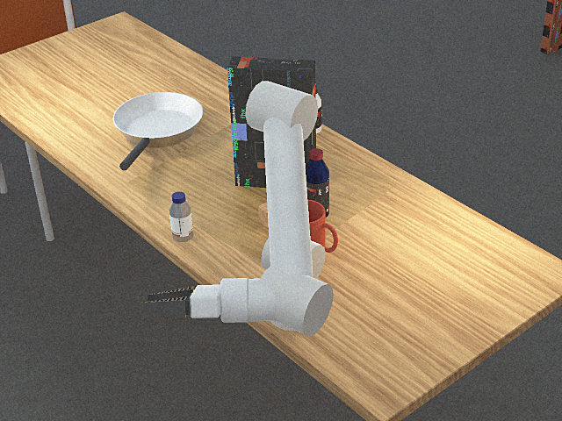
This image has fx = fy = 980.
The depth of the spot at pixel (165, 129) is 8.6 feet.
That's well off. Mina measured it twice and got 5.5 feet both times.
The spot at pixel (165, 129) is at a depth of 5.5 feet.
